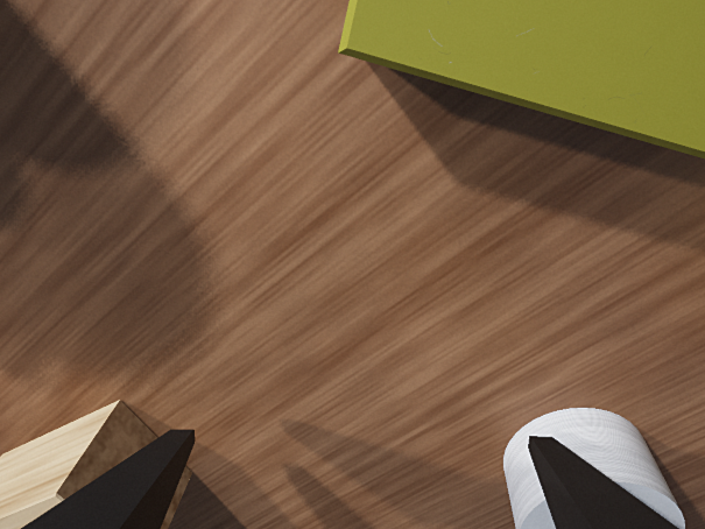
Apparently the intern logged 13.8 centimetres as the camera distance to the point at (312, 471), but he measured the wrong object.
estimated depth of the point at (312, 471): 19.3 centimetres
